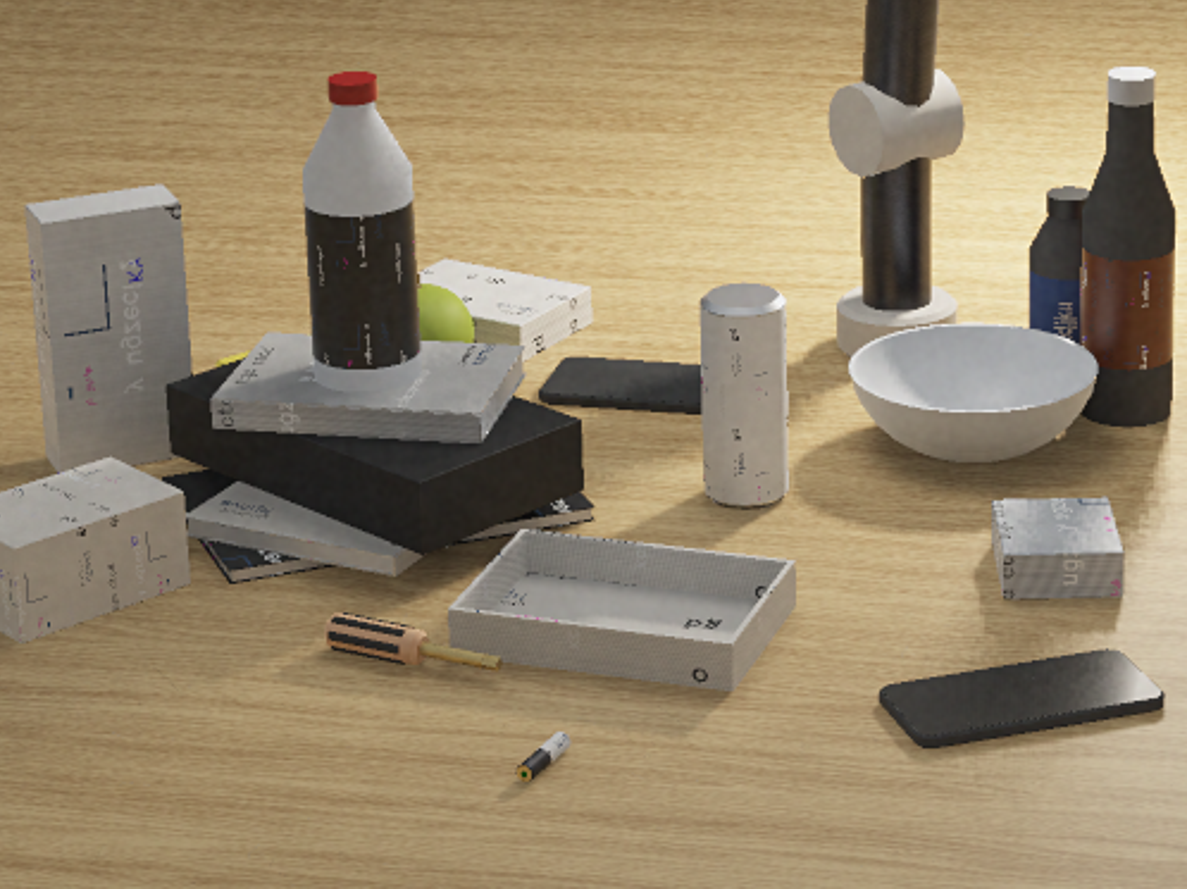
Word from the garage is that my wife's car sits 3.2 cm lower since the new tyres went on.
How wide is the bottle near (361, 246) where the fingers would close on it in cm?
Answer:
The physical width of the bottle near (361, 246) comes out to 7 cm.
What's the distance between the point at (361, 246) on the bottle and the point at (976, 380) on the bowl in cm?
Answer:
Between the point at (361, 246) on the bottle and the point at (976, 380) on the bowl, the distance is 46 cm.
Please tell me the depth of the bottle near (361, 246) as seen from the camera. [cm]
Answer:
The bottle near (361, 246) has a depth from the camera of 240 cm.
